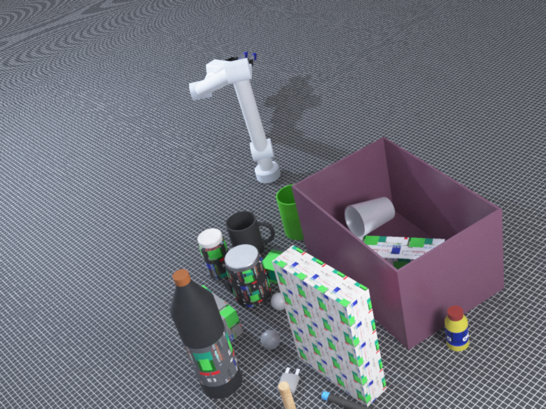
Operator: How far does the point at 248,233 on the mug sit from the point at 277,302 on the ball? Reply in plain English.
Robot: Close to 0.21 metres.
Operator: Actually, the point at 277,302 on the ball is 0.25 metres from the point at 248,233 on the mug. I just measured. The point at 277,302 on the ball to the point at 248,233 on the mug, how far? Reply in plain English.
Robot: Straight line: 0.25 metres.
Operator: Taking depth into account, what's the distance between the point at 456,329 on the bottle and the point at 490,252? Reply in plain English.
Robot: I get 0.21 metres.
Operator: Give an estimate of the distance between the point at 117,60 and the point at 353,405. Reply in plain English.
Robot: 2.3 metres
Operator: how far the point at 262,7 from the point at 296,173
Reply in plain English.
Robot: 1.44 metres
